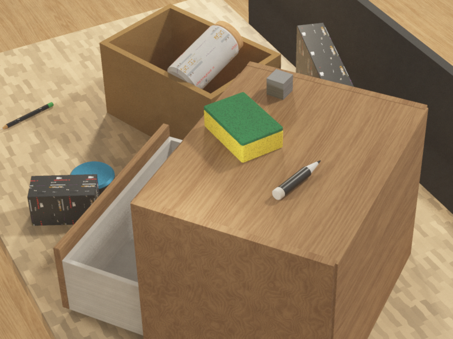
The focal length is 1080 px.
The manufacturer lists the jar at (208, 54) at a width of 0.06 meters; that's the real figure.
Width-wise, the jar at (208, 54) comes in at 0.06 meters.
